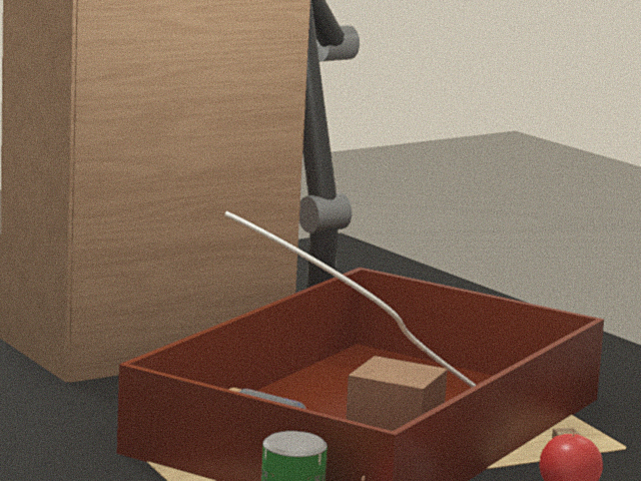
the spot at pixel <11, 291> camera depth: 9.8 ft
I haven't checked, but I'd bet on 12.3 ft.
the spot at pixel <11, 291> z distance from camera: 9.8 ft
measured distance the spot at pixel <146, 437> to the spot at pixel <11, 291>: 1.7 ft
